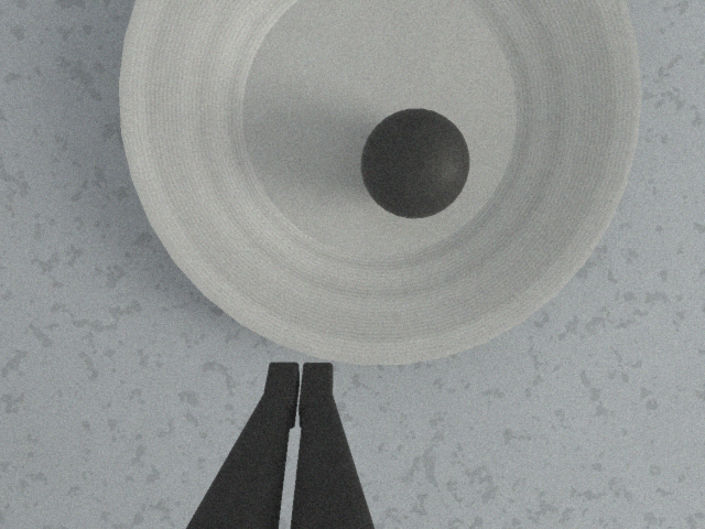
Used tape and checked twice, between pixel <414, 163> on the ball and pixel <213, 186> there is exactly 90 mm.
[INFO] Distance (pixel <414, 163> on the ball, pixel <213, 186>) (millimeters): 90
